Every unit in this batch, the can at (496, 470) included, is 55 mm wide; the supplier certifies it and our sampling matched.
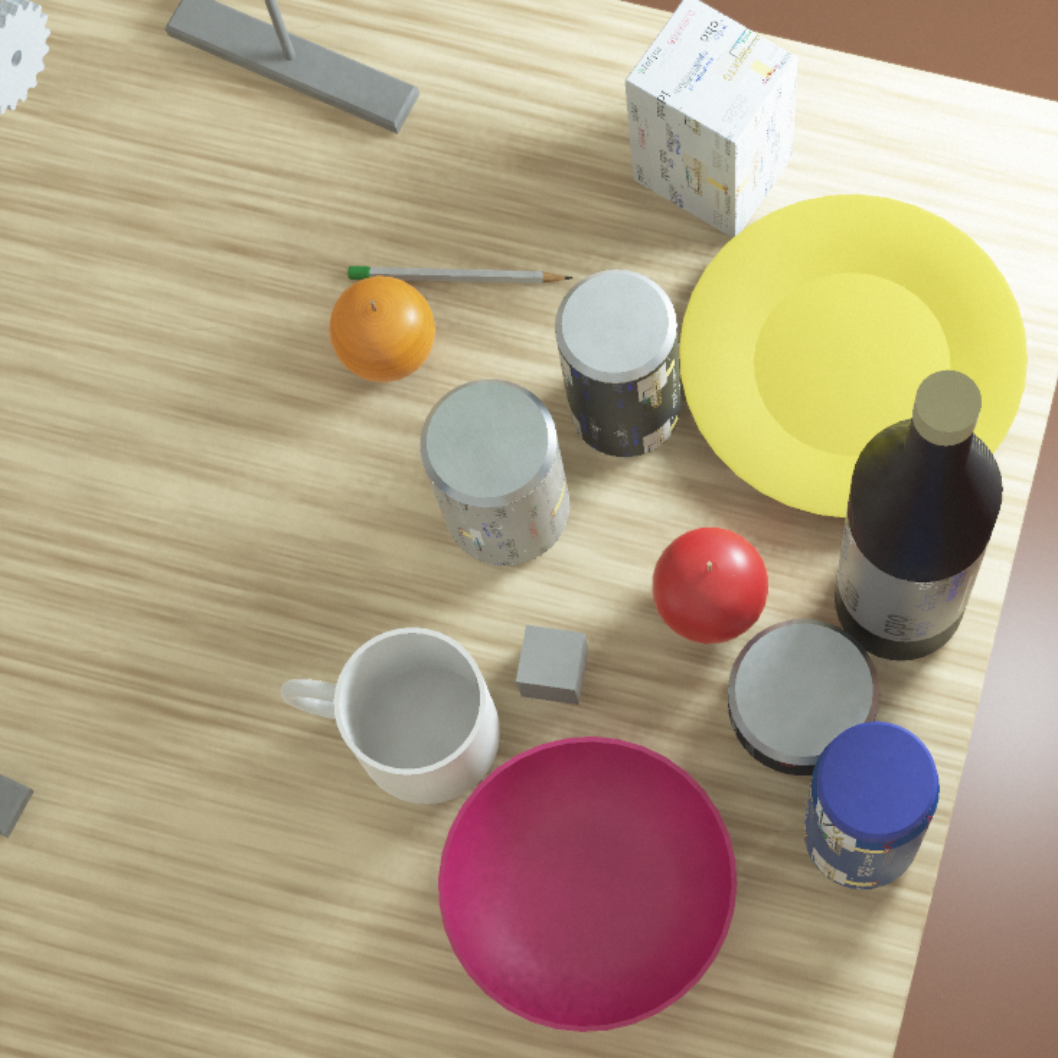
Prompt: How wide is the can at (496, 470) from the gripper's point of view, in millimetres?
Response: 55 mm

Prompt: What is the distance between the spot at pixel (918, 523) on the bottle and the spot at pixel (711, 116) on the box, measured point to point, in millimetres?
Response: 234 mm

